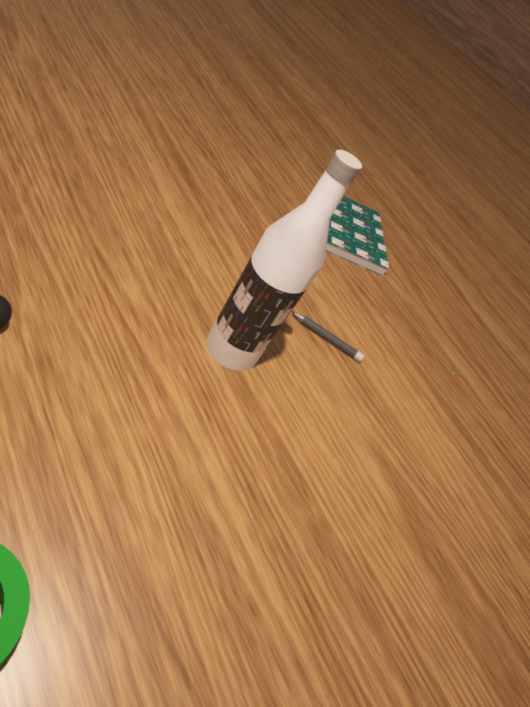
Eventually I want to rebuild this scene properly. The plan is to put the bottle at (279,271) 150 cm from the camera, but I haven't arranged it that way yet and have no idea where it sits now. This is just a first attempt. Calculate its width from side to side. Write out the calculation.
Depth ≈ 57.9 cm
Endpoints: (259, 241), (314, 278)
Size in the image = √((314 − 259)² + (278 − 241)²) = 66 px
Focal length ≈ 520 px
Actual size = depth × size in the image / focal length = 57.9 × 66 / 520 = 7.3 cm
